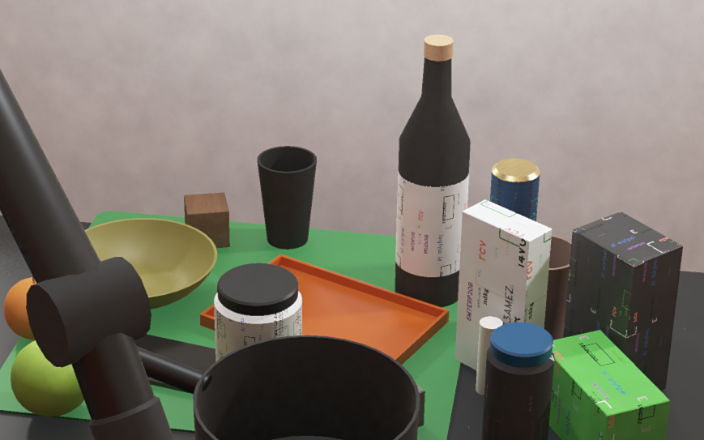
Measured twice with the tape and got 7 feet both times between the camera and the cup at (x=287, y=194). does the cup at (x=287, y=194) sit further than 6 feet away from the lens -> Yep.
